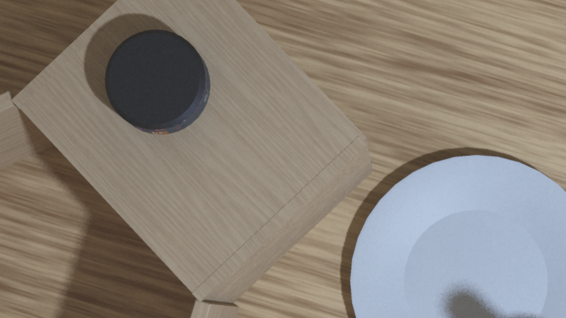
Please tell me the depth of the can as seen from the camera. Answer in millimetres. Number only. 1054
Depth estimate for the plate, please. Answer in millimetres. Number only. 1261
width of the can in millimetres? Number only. 88
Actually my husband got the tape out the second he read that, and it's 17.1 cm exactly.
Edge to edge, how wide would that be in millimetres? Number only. 171
